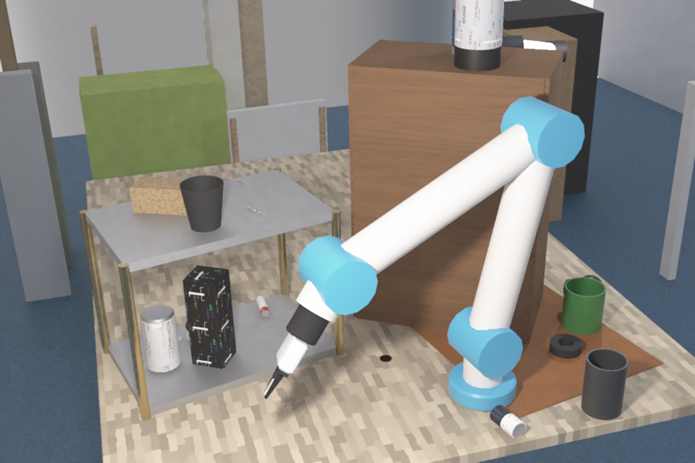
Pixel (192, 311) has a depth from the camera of 1.7 m.
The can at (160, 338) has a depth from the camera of 1.7 m.
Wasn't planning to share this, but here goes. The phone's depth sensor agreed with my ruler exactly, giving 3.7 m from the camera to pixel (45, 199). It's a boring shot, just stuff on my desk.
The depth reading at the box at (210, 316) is 1.7 m.
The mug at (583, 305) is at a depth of 1.8 m.
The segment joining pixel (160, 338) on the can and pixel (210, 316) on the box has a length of 0.1 m.
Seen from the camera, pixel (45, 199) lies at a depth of 3.7 m.
